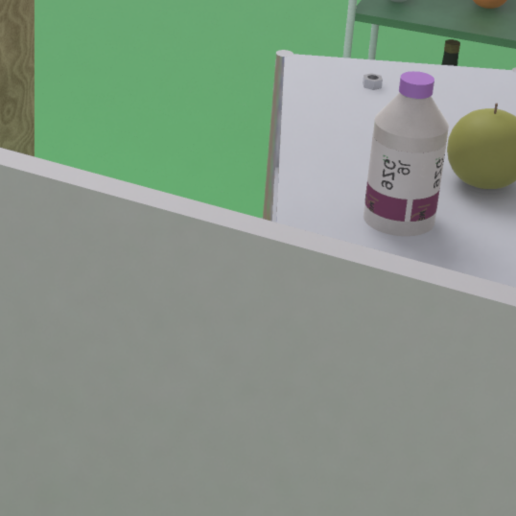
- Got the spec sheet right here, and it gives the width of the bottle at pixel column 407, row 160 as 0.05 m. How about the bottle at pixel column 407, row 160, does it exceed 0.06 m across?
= nope
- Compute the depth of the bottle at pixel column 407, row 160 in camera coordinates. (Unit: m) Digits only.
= 1.14
